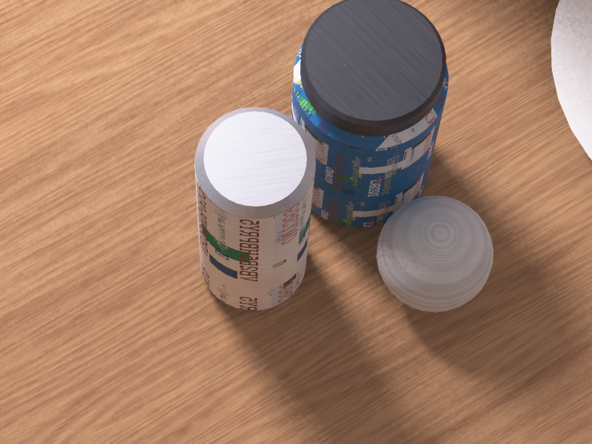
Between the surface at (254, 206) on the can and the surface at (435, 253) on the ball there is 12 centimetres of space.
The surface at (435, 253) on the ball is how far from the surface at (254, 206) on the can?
12 centimetres
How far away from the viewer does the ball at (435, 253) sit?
92.2 centimetres
